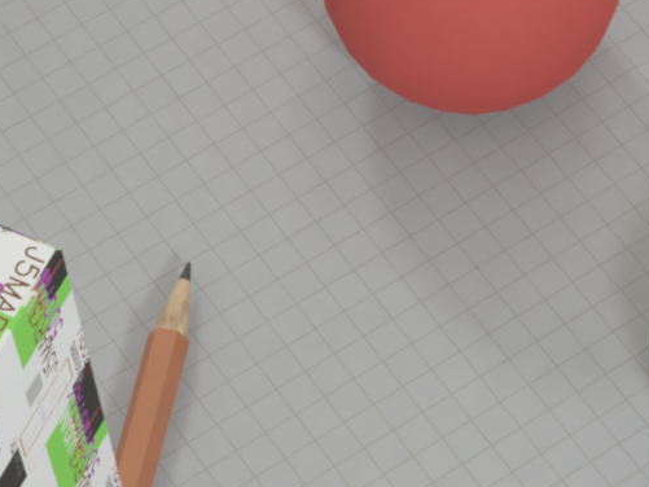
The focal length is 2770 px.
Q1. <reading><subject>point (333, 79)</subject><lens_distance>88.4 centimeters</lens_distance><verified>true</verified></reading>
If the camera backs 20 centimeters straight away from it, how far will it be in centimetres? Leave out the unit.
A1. 108.4

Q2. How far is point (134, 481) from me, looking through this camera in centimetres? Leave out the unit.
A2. 80.2

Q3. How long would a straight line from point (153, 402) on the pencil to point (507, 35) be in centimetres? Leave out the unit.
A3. 14.9

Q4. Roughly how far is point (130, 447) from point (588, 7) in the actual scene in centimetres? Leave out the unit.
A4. 18.8

